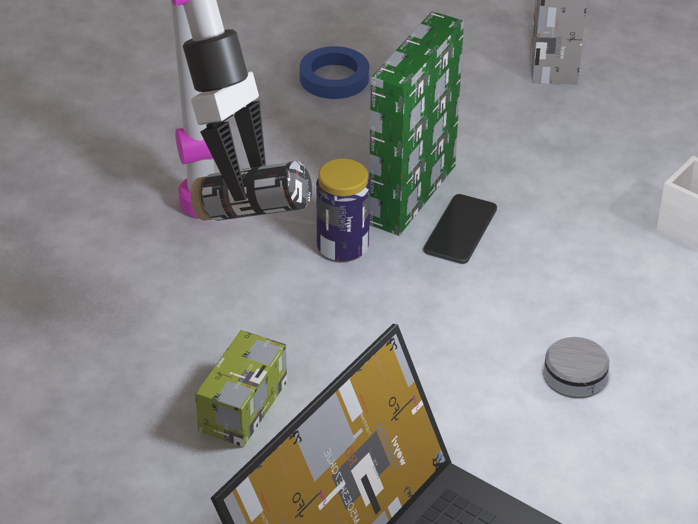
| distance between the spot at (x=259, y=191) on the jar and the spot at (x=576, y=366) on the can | 0.49m |
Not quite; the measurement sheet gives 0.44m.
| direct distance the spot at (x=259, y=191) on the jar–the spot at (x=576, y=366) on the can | 0.44m |
